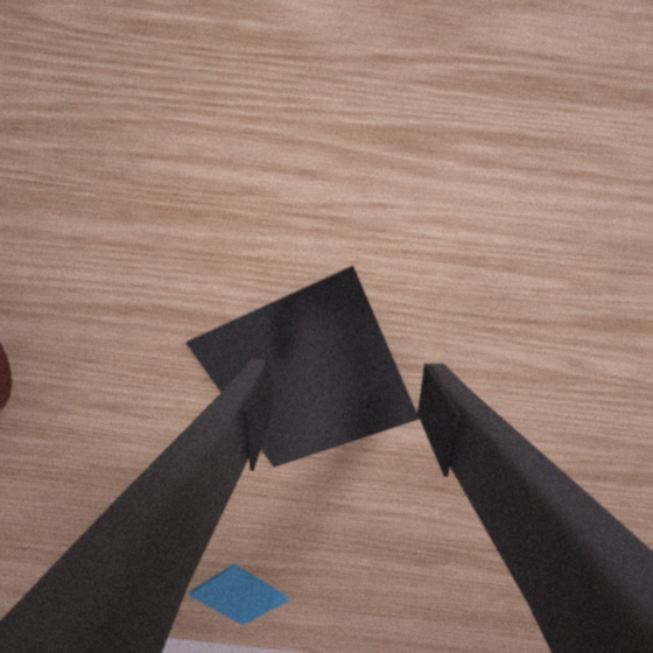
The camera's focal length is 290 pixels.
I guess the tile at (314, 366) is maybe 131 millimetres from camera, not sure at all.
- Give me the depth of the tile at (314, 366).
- approximately 135 millimetres
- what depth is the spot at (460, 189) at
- approximately 107 millimetres
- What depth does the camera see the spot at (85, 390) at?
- approximately 148 millimetres
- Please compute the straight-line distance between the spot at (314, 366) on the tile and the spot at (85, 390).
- approximately 120 millimetres
